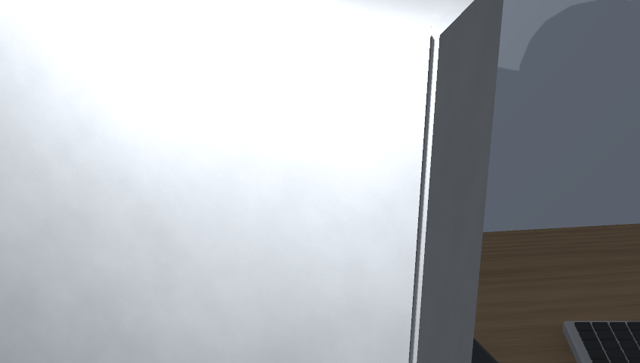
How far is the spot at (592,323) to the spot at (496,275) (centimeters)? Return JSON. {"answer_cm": 16.1}
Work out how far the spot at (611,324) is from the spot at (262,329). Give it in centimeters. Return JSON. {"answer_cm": 63.9}
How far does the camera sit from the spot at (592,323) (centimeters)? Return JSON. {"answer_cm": 141}
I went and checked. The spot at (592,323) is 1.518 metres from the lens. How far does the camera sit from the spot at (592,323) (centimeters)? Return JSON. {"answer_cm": 151.8}
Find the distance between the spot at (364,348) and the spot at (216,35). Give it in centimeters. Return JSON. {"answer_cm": 23.7}
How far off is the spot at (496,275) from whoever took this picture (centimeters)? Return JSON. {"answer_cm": 165.9}
